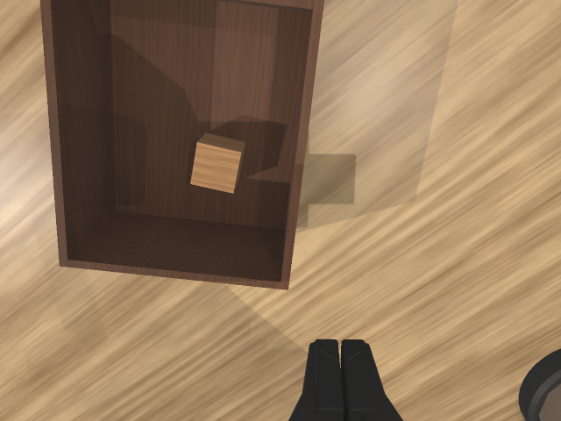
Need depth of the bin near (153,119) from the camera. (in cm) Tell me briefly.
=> Maybe 29.3cm.
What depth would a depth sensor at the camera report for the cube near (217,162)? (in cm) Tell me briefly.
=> Looks like 27.5cm.
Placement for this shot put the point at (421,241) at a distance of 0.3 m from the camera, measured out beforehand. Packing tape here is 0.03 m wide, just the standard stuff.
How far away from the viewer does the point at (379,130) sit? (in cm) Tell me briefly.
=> Depth: 27.6cm.
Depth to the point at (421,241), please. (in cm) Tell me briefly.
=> The camera is 30cm from the point at (421,241).
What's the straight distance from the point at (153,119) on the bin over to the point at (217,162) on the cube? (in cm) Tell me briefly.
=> 4.9cm
